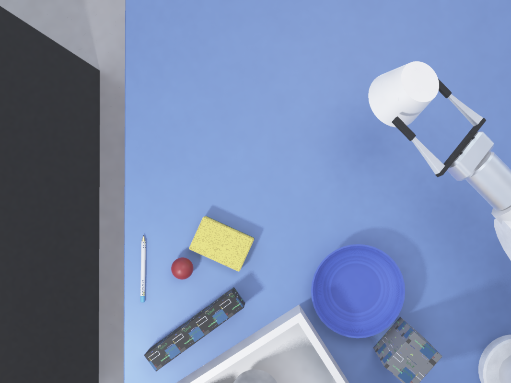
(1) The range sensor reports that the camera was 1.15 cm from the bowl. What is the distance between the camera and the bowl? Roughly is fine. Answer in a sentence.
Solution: It looks closer to 1.15m, so I'd double-check that 1.15 cm.
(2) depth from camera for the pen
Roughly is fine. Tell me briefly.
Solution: Around 1.14m.
